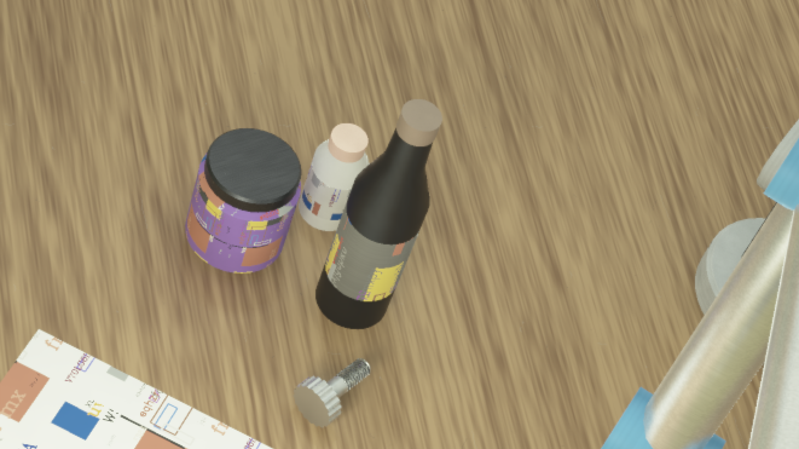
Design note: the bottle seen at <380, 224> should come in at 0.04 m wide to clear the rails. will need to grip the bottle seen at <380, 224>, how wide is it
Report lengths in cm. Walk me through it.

Distance from the camera ≈ 145.2 cm
Edges: (347, 200), (419, 226)
Size in the image = sqrt((419 - 347)^2 + (226 - 200)^2) = 77 px
Focal length ≈ 1930 px
True size = distance from the camera * size in the image / focal length = 145.2 * 77 / 1930 = 5.8 cm
